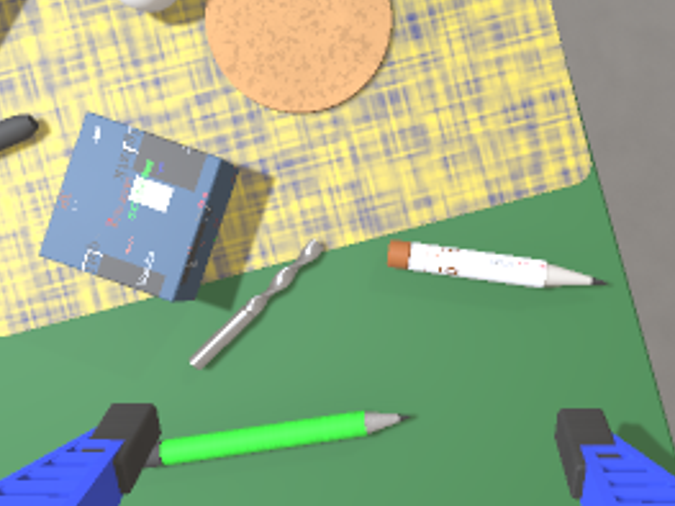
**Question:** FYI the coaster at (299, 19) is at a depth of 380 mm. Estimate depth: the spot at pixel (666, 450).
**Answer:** 354 mm.

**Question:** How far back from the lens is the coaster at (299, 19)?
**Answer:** 380 mm.

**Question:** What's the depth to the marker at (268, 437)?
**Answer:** 366 mm.

